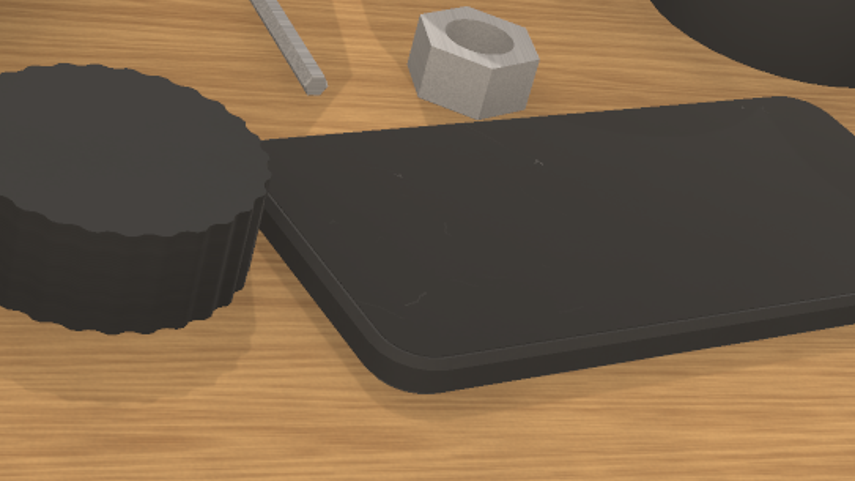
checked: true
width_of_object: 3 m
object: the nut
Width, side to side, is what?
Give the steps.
3 m can't be right, so I'll go by the picture.
Distance: about 47.6 cm
Edges: (413, 43), (531, 83)
Apparent size = sqrt((531 - 413)^2 + (83 - 43)^2) = 125 px
Focal length: about 2100 px
Actual size = distance * apparent size / focal length = 47.6 * 125 / 2100 = 2.8 cm
